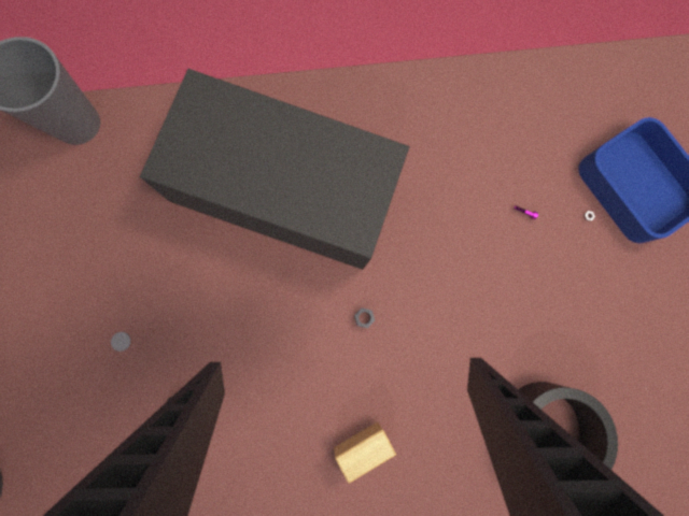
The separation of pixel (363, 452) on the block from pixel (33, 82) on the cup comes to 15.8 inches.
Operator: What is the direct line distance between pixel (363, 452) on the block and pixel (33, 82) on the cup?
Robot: 15.8 inches
